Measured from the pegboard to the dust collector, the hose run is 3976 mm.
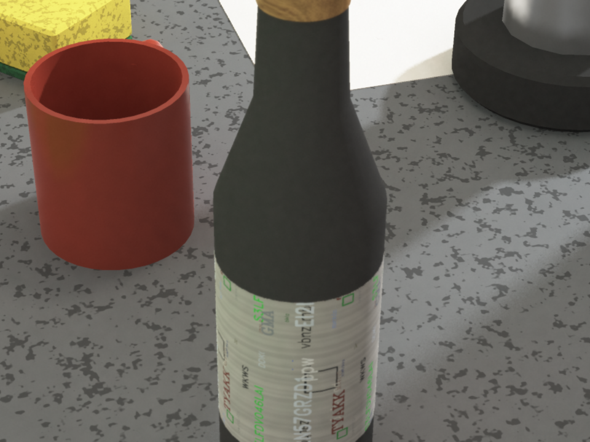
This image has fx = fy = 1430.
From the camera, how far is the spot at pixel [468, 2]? roughly 823 mm
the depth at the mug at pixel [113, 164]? roughly 642 mm
